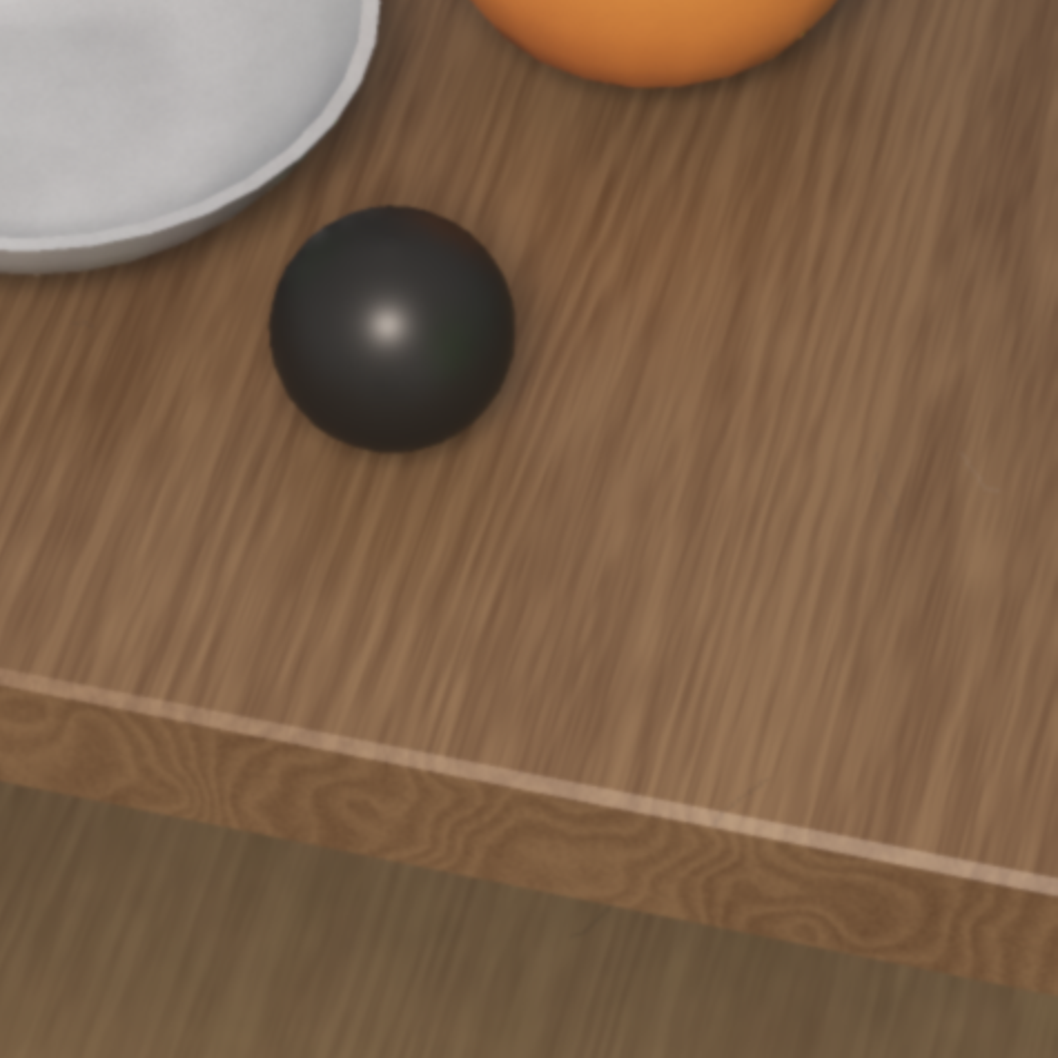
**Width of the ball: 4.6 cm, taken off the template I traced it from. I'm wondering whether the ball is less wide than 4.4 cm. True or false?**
False.

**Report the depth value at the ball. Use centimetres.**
~106.3 cm.

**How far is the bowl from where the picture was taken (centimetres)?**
~117.6 cm.

